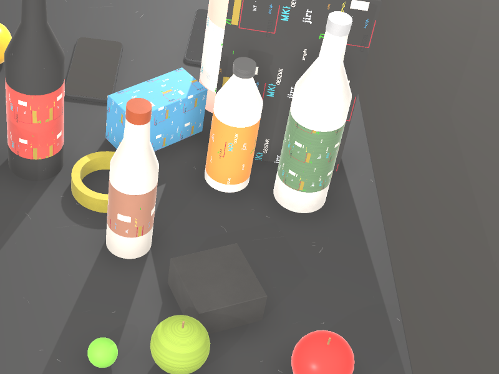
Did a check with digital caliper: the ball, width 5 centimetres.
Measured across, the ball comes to 5 centimetres.
